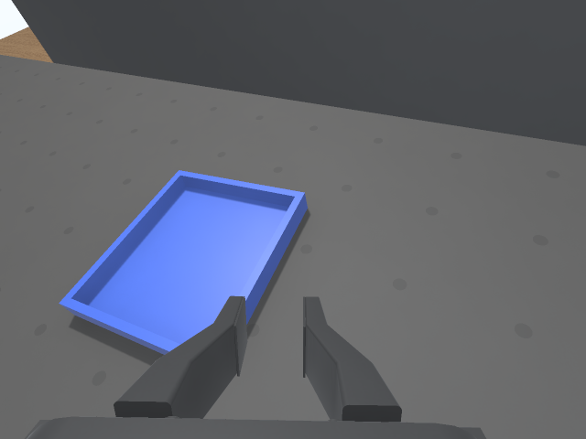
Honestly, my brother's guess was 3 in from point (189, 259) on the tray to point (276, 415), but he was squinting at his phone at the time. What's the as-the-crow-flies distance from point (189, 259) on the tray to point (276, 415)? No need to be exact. 4 in.
